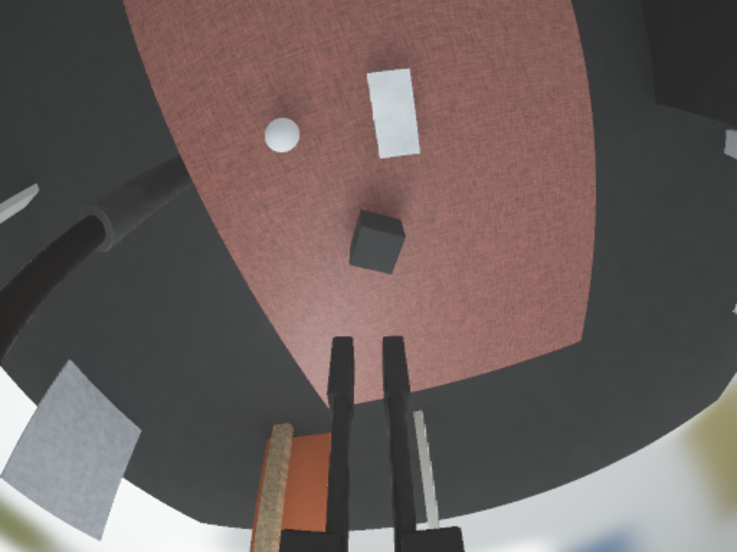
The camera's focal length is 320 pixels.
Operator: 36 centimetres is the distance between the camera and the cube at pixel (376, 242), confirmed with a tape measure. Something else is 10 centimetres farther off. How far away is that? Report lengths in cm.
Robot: 46 centimetres
